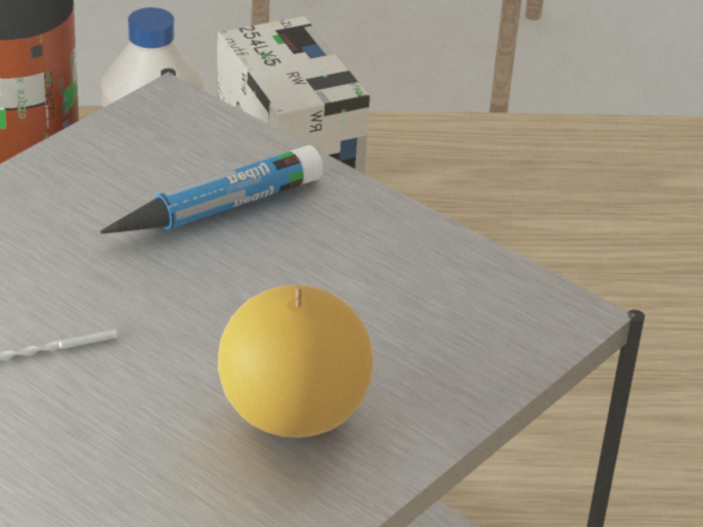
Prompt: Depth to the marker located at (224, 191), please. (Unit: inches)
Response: 38

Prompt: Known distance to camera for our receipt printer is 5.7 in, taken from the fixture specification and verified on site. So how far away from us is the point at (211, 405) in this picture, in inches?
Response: 33.8

